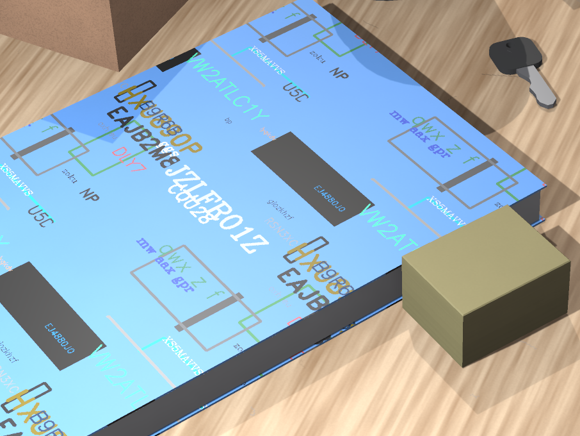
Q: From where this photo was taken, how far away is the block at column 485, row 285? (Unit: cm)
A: 74 centimetres
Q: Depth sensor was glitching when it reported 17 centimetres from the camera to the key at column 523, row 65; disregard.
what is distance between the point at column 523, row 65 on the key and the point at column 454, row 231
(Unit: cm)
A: 14 centimetres
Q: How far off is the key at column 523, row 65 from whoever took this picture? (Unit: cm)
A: 88 centimetres
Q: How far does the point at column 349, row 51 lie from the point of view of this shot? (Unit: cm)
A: 87 centimetres
